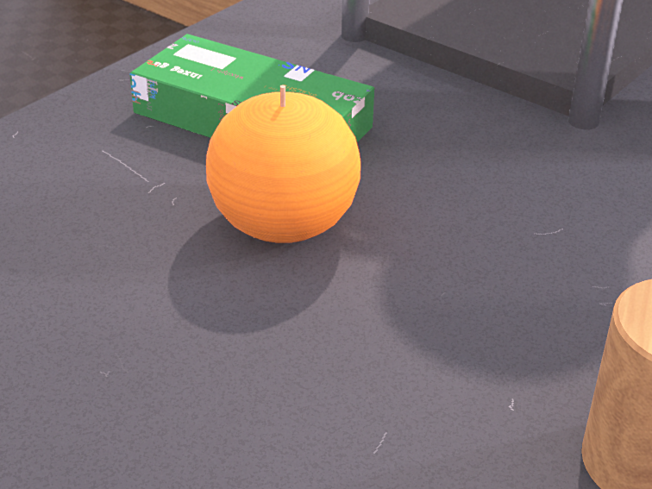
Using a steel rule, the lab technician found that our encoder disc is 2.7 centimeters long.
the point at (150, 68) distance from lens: 61.4 centimeters.
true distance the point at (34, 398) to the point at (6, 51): 199 centimeters.
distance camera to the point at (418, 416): 44.4 centimeters.
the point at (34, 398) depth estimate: 44.7 centimeters.
